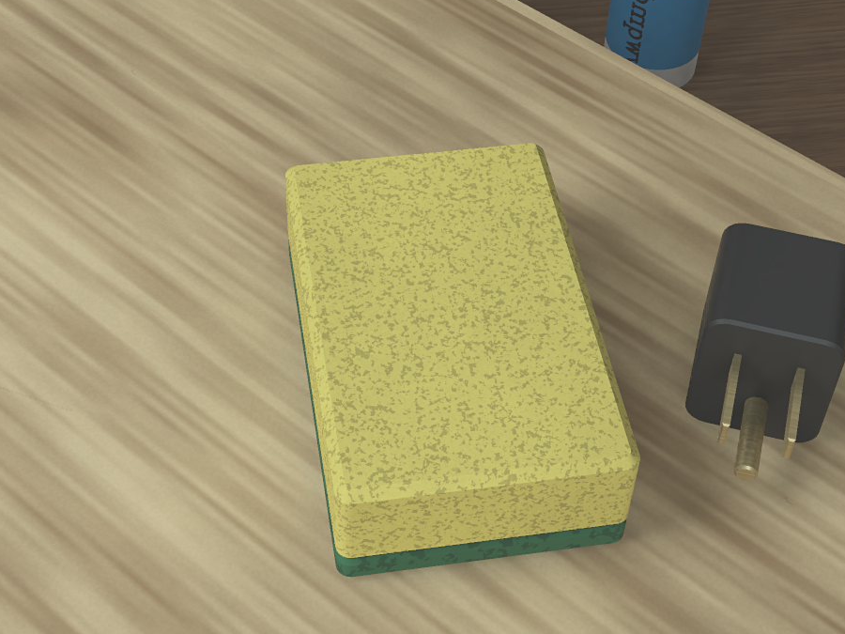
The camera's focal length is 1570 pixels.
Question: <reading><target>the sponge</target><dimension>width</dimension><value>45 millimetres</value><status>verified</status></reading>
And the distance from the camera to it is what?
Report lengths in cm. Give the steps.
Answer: Real size ≈ 4.5 cm (your figure)
Opposite edges: (307, 376), (600, 332)
Size in the image = √((600 - 307)² + (376 - 332)²) = 296 px
Distance = focal length · real size / size in the image = 1570 · 4.5 / 296 = 23.9 cm
